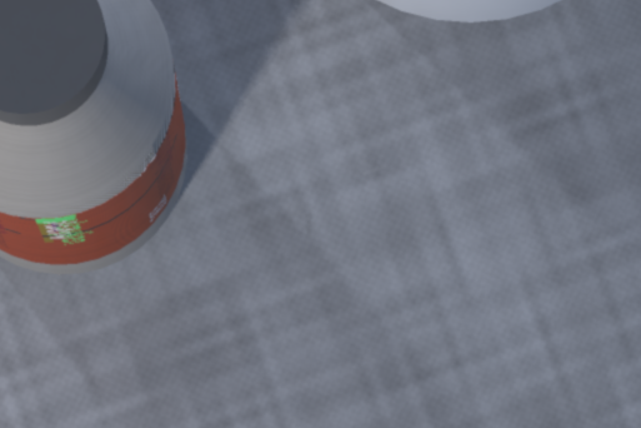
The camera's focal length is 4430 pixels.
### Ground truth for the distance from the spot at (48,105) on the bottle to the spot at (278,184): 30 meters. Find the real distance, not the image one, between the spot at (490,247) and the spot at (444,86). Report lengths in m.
approximately 0.036 meters

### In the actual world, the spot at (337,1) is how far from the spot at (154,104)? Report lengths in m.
approximately 0.11 meters

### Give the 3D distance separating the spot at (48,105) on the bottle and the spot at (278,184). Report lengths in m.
That 30 meters doesn't fit this picture. I'd estimate 0.139 meters.

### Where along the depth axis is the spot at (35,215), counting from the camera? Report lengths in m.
approximately 0.867 meters

